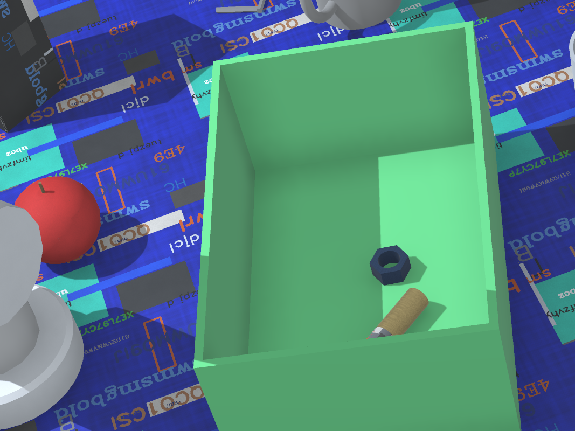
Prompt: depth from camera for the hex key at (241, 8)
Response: 160.9 centimeters.

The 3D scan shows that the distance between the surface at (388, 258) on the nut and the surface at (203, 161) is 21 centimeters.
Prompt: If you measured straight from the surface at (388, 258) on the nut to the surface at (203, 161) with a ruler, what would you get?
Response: 21 centimeters.

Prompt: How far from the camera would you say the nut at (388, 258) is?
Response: 137.3 centimeters.

